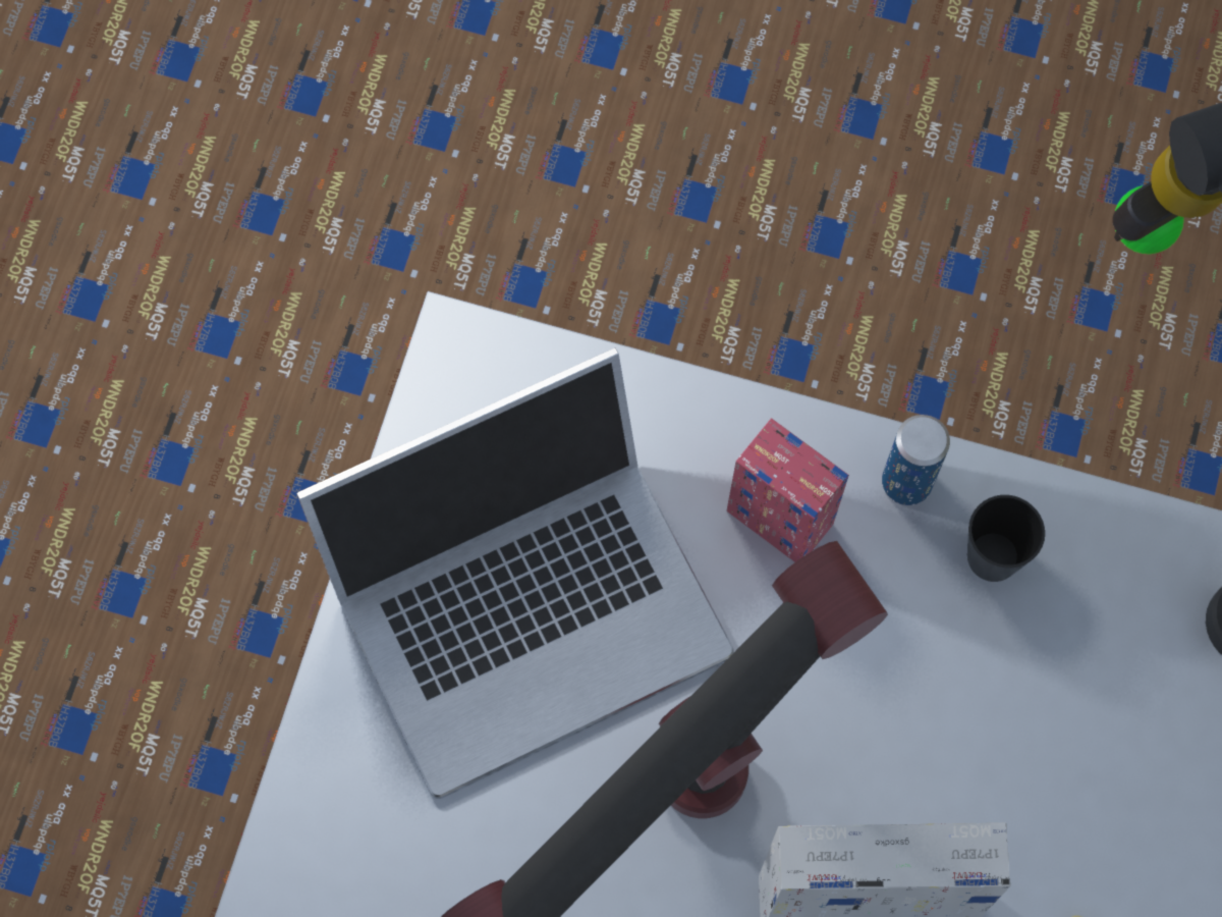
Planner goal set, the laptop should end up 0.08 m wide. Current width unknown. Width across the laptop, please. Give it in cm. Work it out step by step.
Distance from the camera ≈ 259.6 cm
Opposite edges: (361, 649), (661, 512)
Span in pixels = √((661 - 361)² + (649 - 512)²) = 330 px
Focal length ≈ 2570 px
Actual span = distance from the camera × span in pixels / focal length = 259.6 × 330 / 2570 = 33.3 cm
